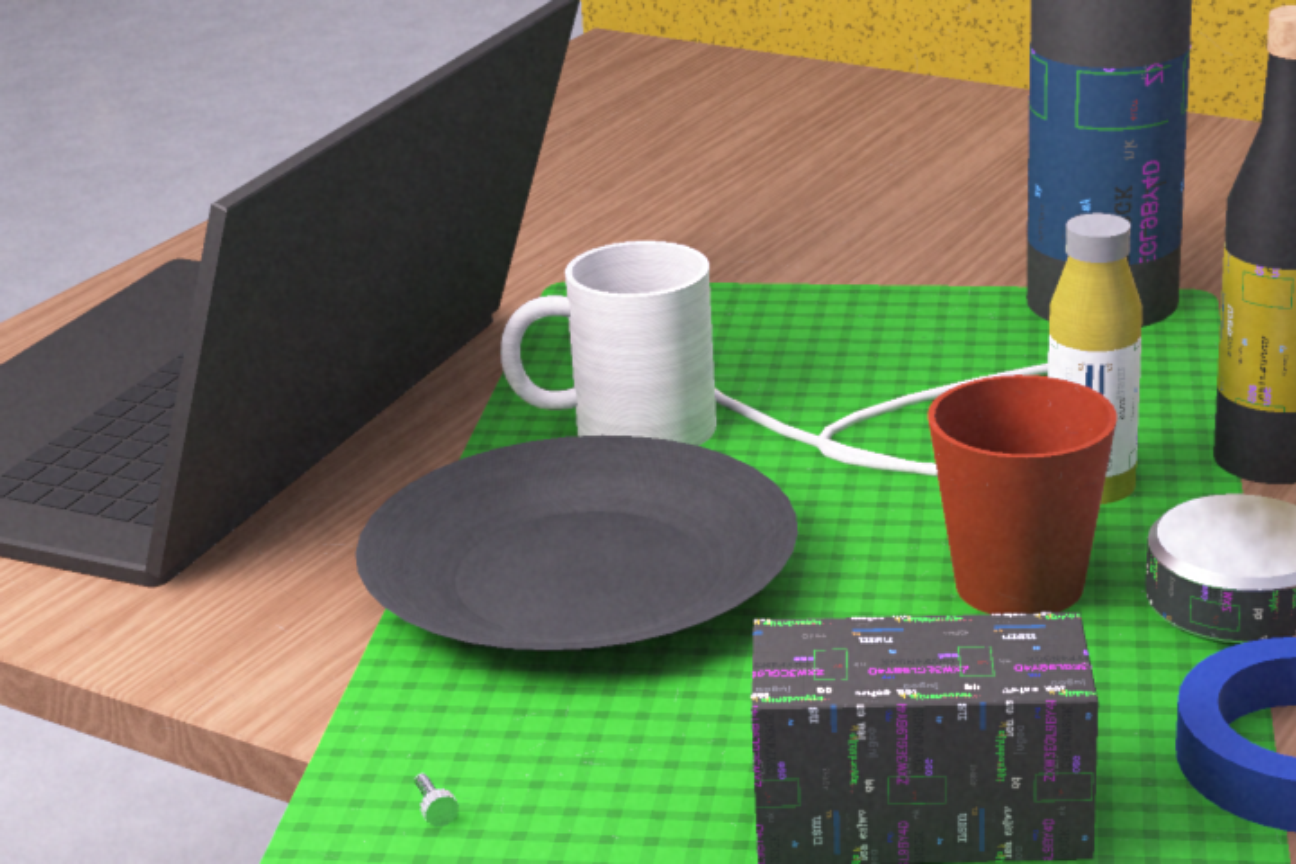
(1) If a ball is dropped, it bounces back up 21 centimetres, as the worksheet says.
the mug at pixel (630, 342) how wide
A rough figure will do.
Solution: 11 centimetres
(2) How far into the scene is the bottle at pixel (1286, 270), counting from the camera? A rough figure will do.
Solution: 115 centimetres
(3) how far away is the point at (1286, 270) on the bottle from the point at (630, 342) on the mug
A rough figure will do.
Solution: 32 centimetres
